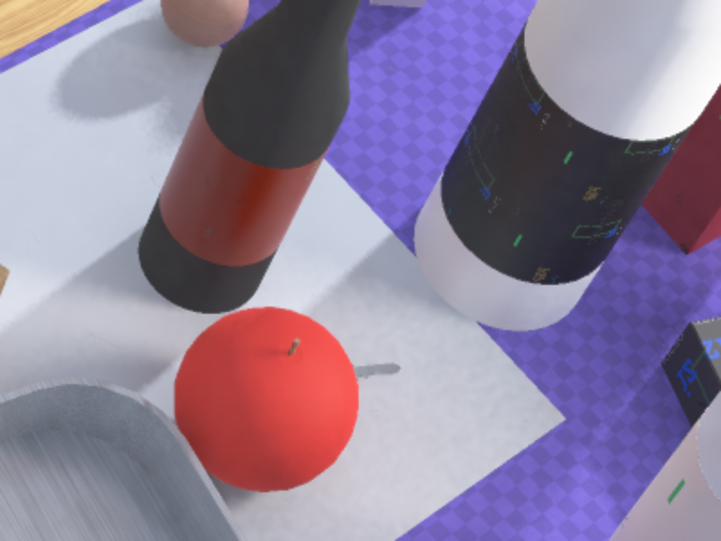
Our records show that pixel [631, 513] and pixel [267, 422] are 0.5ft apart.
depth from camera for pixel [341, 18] 3.8ft.
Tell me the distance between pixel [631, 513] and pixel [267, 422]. 0.5ft.
